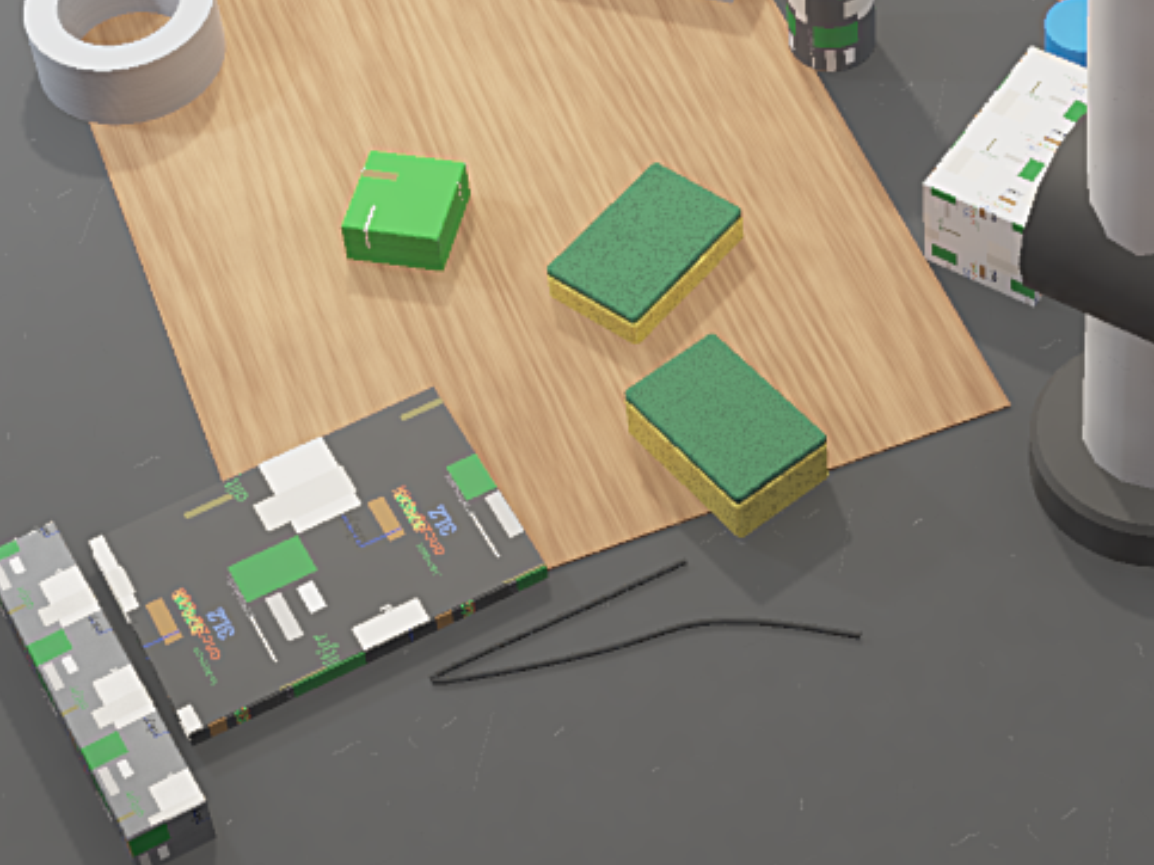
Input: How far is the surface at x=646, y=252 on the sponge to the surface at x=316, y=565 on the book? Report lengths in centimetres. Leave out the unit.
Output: 26
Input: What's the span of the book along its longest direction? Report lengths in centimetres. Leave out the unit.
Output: 21
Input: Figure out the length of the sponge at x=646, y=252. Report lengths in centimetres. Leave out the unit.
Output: 10
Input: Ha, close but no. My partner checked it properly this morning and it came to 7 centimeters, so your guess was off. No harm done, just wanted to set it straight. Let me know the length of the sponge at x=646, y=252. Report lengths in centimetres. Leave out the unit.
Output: 7
